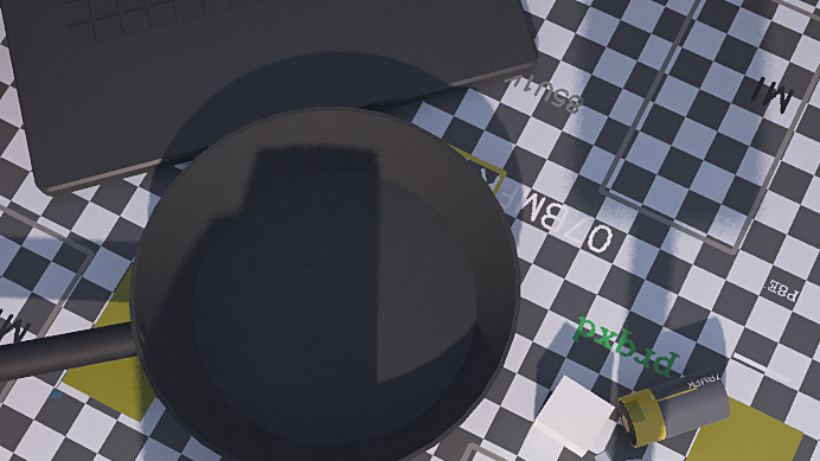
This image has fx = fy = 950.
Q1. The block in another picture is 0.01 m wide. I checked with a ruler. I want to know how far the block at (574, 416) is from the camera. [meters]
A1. 0.578

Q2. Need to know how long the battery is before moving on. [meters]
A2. 0.065

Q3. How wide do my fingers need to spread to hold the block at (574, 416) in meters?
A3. 0.035

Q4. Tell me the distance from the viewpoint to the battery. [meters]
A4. 0.574

